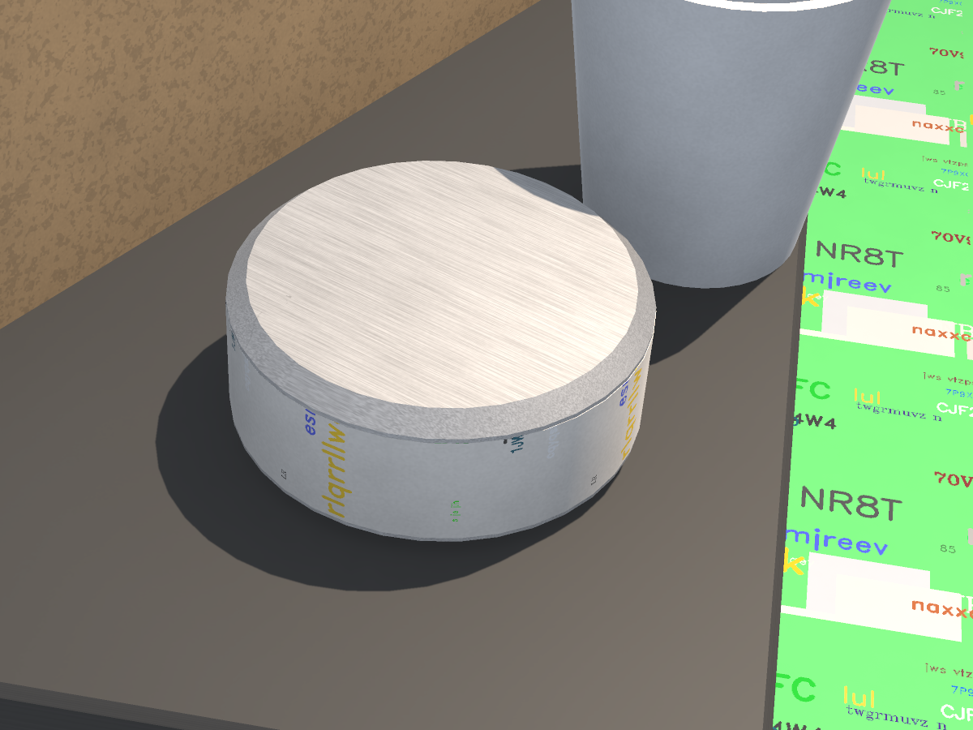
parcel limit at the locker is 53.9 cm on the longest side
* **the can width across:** 8.2 cm.
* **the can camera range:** 36.4 cm.
